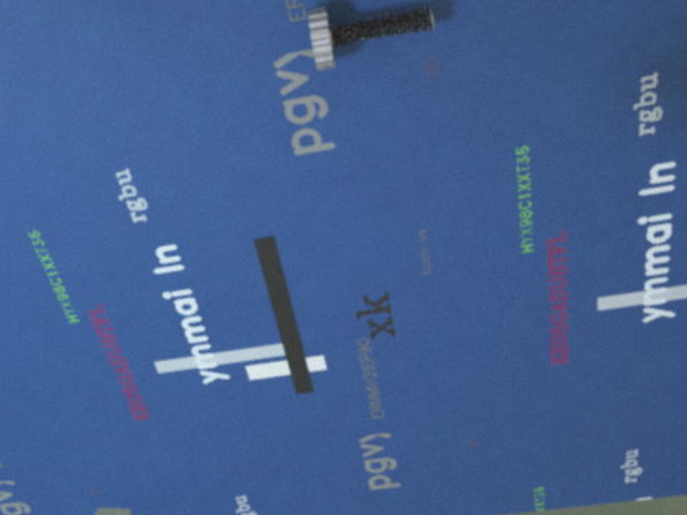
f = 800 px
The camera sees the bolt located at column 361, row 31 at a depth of 0.249 m.
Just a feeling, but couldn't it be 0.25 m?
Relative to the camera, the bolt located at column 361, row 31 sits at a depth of 0.249 m.
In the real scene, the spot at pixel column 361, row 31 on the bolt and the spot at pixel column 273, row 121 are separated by 0.048 m, point to point.
